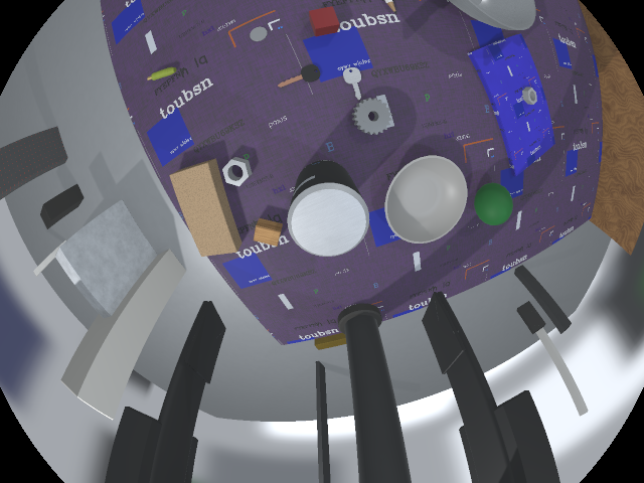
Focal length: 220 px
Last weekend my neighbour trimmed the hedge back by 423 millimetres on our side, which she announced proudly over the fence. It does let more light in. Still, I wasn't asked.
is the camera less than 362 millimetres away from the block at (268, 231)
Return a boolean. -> True
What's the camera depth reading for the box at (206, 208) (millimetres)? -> Approx. 265 millimetres.
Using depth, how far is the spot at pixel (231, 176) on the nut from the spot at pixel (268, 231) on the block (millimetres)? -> Approx. 89 millimetres.
